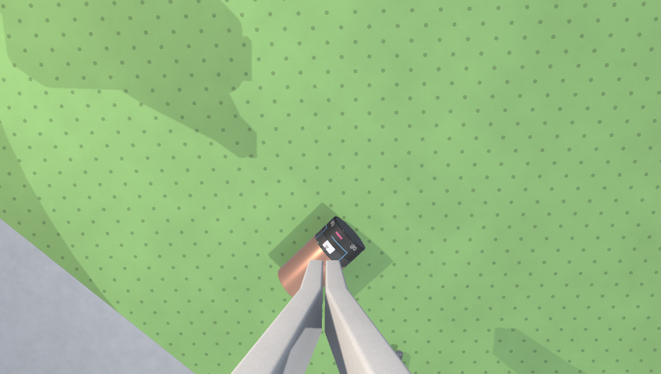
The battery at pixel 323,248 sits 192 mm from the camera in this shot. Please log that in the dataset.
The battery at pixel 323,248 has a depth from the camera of 192 mm.
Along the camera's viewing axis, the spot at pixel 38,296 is 1049 mm out.
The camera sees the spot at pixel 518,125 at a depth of 202 mm.
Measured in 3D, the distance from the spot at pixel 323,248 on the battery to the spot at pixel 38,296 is 1283 mm.
